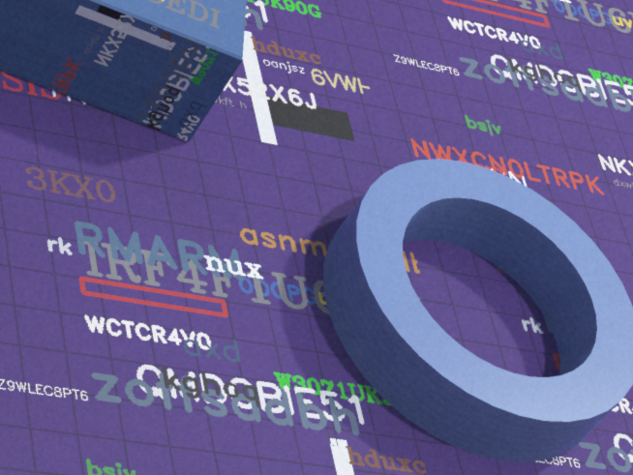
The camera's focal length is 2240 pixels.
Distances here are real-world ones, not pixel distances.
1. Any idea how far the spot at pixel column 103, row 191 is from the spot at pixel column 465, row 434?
14.3 cm
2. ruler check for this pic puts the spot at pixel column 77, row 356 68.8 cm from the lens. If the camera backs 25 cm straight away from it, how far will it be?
93.8 cm
